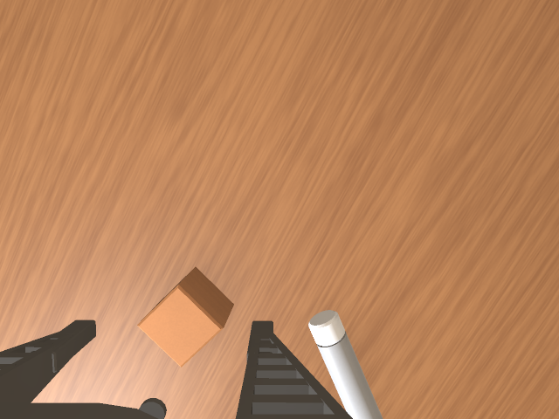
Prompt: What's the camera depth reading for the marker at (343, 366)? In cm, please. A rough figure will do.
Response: The depth is 15cm.

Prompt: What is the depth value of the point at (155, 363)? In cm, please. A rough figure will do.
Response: About 17cm from the camera.

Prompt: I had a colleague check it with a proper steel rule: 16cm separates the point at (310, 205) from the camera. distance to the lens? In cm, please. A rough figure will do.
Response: No need to estimate: it's 16cm.

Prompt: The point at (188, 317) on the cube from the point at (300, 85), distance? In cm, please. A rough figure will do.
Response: 11cm

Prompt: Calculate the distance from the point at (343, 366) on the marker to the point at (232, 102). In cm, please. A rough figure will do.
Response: Straight line: 13cm.

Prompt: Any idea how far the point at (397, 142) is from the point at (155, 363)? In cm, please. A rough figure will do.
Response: 16cm

